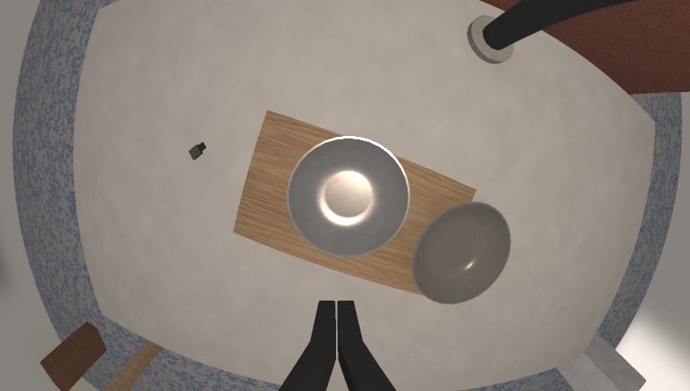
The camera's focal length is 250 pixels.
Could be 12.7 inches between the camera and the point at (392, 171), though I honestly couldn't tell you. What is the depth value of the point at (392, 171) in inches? Approximately 14.4 inches.
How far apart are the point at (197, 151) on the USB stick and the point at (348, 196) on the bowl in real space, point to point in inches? Approximately 10.5 inches.
